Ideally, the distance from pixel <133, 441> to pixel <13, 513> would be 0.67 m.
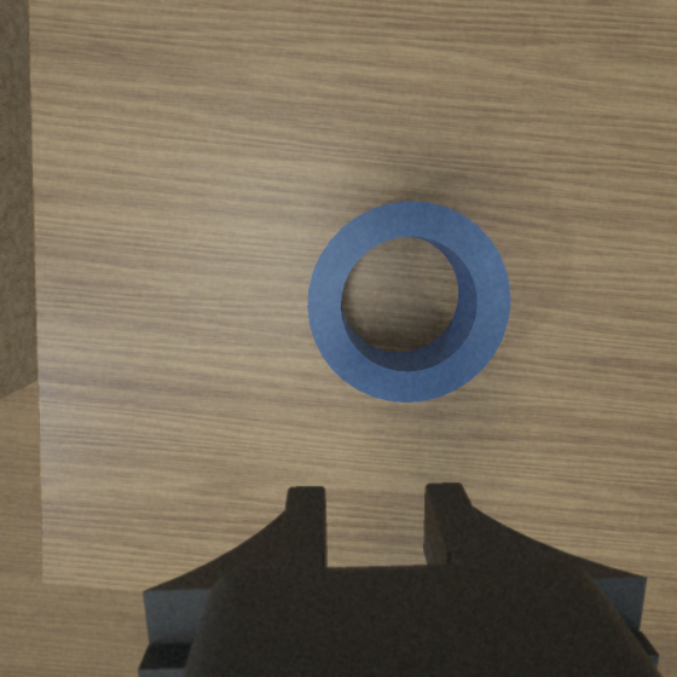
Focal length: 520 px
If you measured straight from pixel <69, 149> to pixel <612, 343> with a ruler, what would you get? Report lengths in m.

0.366

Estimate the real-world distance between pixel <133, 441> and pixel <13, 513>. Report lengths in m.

1.15

